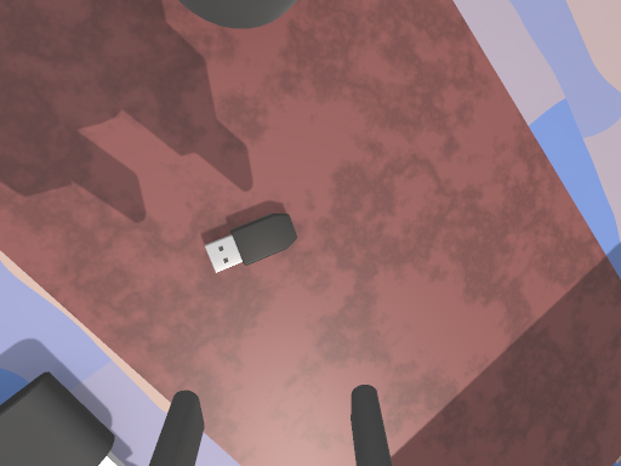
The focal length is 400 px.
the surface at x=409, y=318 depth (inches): 7.9
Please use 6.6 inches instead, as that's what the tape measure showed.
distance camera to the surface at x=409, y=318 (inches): 6.6
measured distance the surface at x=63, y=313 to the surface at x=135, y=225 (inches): 1.4
